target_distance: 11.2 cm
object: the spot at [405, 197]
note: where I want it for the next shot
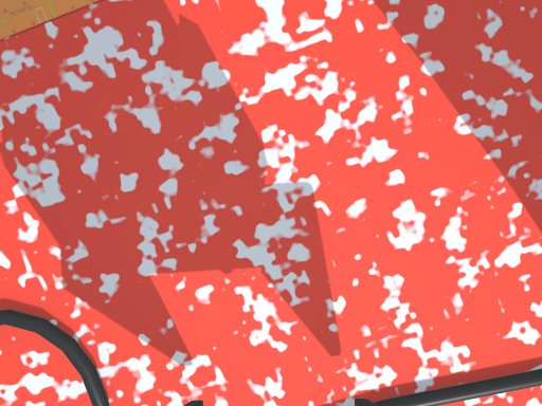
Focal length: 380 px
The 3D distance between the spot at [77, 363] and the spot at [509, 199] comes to 18.1 cm.
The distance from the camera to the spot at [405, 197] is 15.1 cm.
